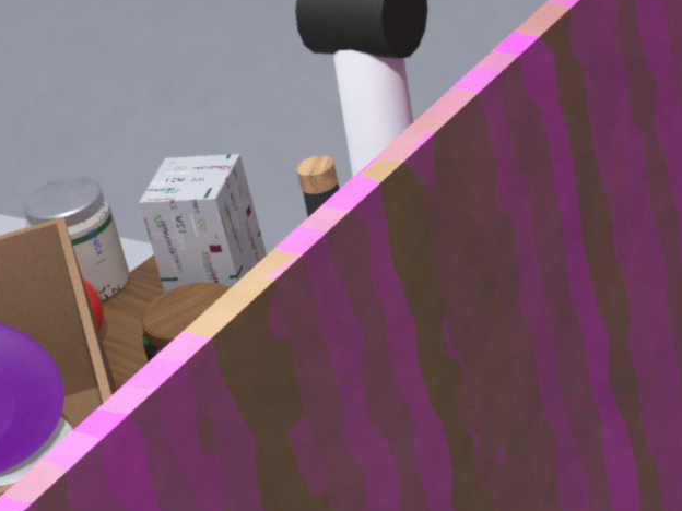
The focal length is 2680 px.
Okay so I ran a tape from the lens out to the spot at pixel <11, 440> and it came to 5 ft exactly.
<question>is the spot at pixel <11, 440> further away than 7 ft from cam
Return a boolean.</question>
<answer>false</answer>
